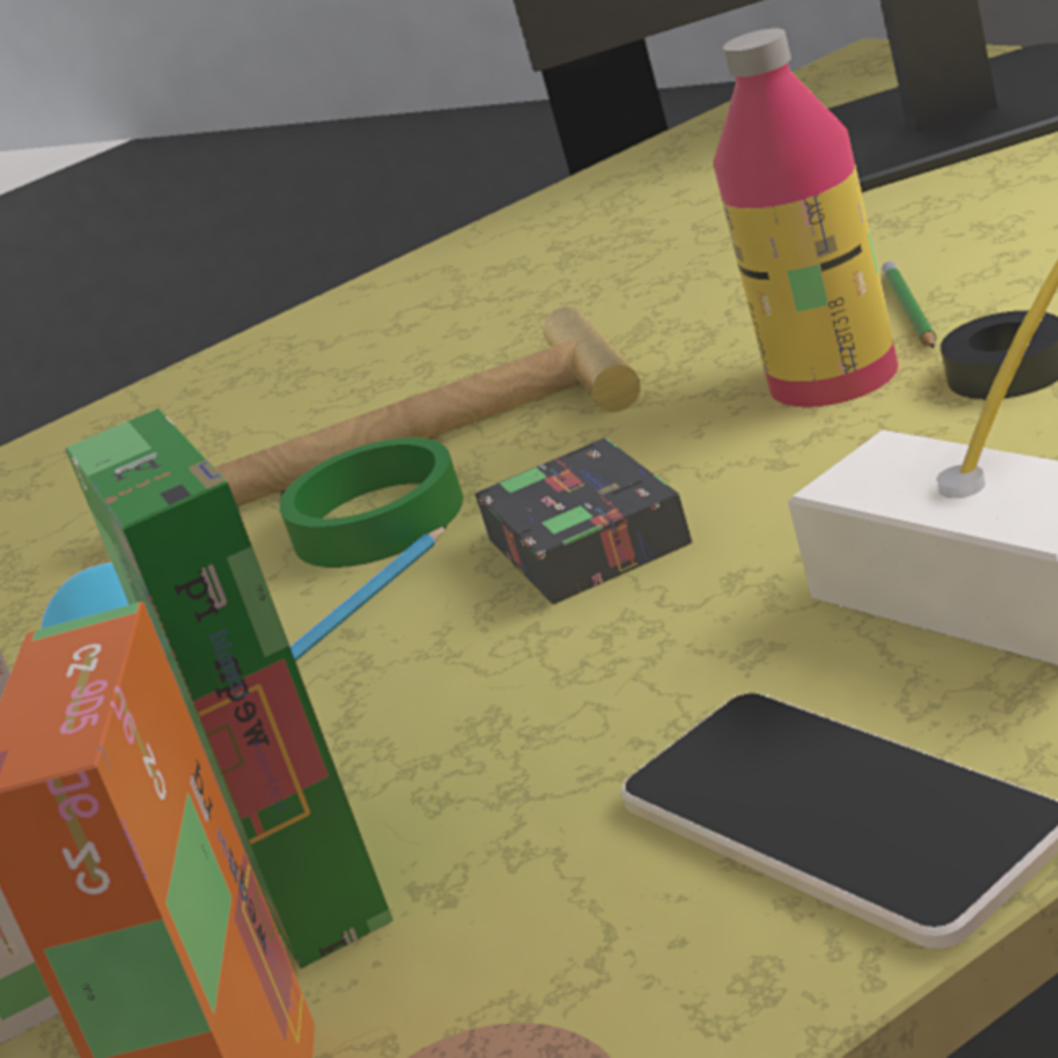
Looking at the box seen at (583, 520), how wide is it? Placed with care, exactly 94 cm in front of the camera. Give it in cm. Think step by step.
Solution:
Depth = 94.0 cm (given)
Edges: (503, 553), (666, 483)
Apparent size = √((666 − 503)² + (553 − 483)²) = 177 px
Focal length ≈ 1930 px
Real size = depth × apparent size / focal length = 94.0 × 177 / 1930 = 8.6 cm
